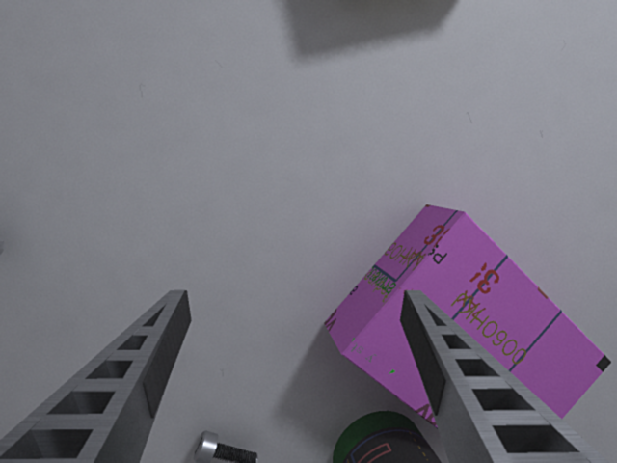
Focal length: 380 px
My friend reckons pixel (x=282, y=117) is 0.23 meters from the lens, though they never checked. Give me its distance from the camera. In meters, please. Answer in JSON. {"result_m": 0.188}
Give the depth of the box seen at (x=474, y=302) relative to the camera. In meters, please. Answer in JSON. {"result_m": 0.182}
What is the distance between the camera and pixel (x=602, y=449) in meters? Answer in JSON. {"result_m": 0.265}
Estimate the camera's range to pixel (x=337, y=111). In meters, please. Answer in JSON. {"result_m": 0.193}
